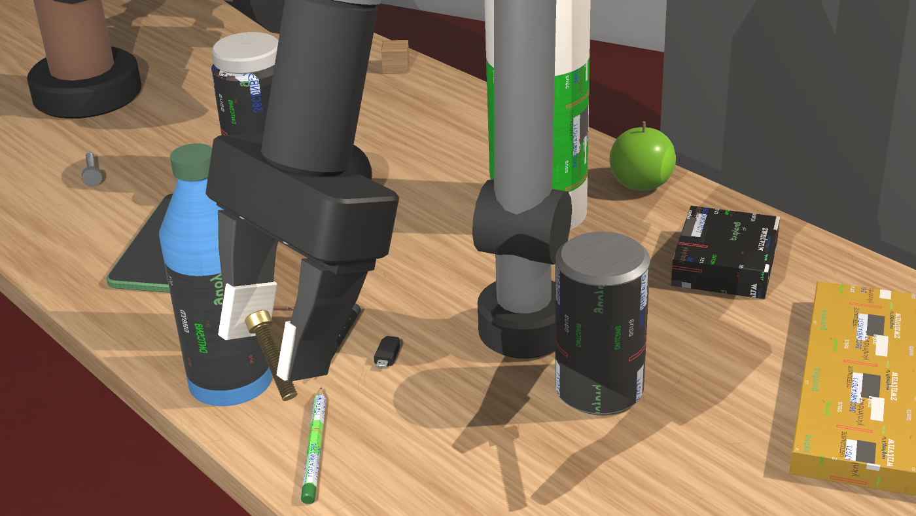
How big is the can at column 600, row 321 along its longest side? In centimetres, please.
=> Roughly 13.4 centimetres
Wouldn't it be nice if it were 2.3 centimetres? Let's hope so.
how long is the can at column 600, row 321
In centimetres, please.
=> Roughly 13.4 centimetres
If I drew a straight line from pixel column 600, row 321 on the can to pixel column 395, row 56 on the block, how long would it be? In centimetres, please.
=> Roughly 62.3 centimetres
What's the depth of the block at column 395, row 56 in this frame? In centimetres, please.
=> Roughly 144.5 centimetres
